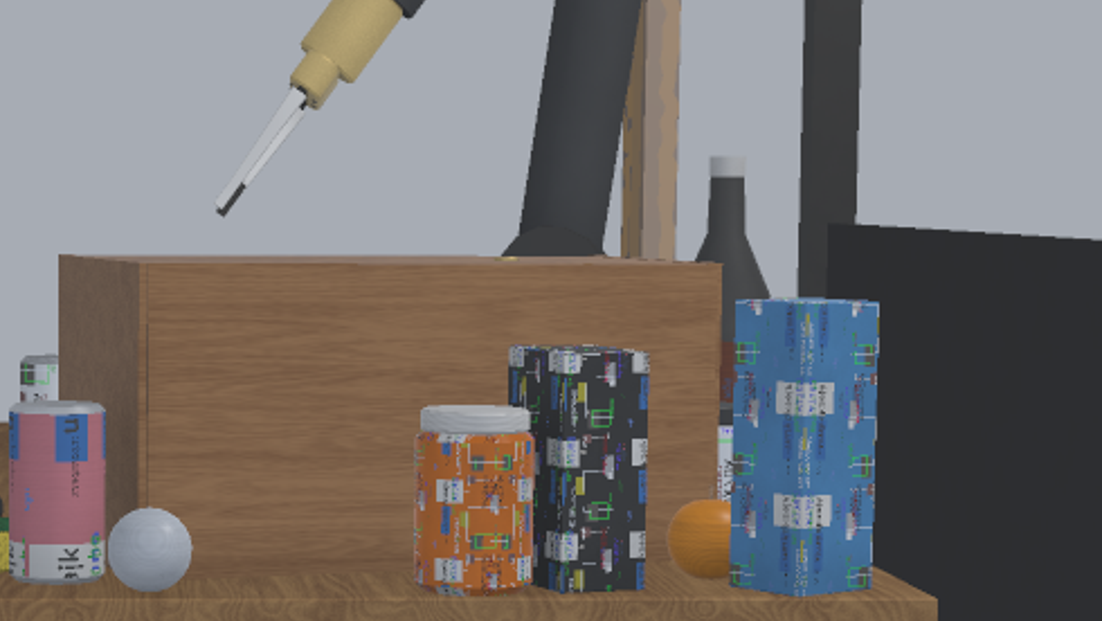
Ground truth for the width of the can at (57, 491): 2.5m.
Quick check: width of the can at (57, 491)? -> It looks closer to 0.06m, so I'd double-check that 2.5m.
